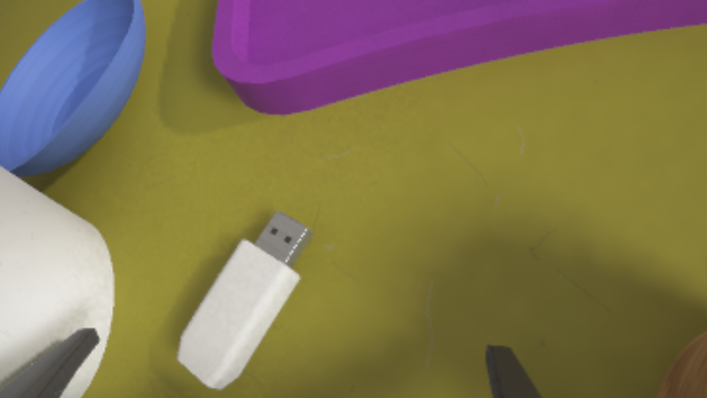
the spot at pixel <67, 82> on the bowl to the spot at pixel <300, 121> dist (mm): 149
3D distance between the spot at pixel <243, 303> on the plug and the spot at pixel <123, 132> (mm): 110
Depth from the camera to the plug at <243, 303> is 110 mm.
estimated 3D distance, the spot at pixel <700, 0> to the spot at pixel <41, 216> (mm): 223
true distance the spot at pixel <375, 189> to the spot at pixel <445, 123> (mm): 28
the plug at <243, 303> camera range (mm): 110
